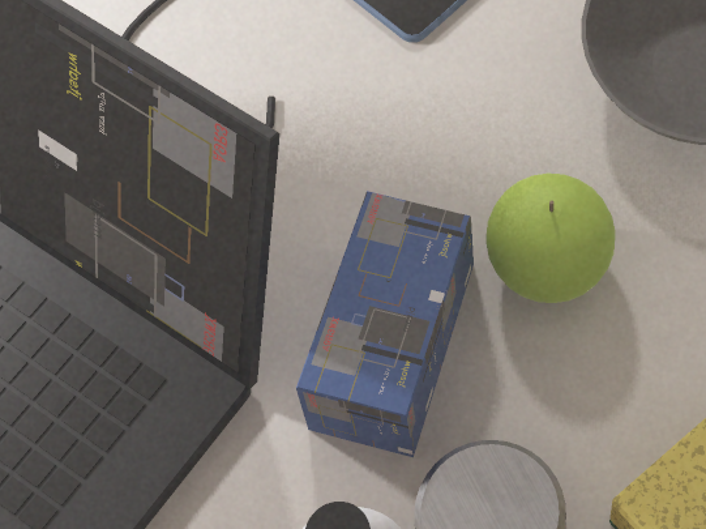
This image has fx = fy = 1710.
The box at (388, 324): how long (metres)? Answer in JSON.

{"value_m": 0.142}

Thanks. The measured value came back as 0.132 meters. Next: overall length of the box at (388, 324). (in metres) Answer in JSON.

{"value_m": 0.132}

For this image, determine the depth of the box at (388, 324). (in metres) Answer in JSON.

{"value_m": 0.904}

